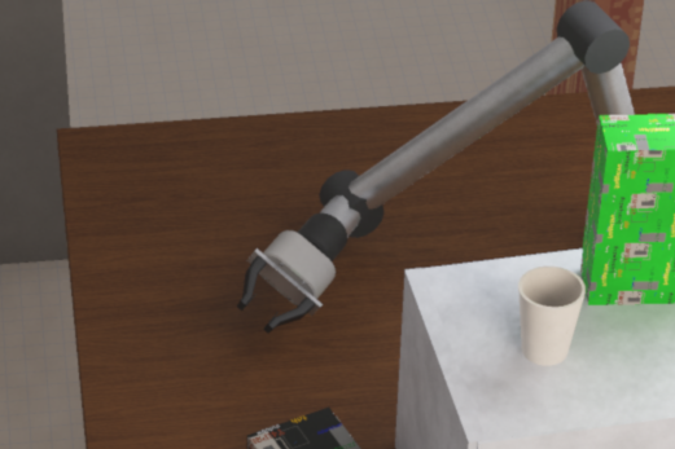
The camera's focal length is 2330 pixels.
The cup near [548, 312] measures 0.06 metres across.
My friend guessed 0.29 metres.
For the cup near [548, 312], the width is 0.06 metres.
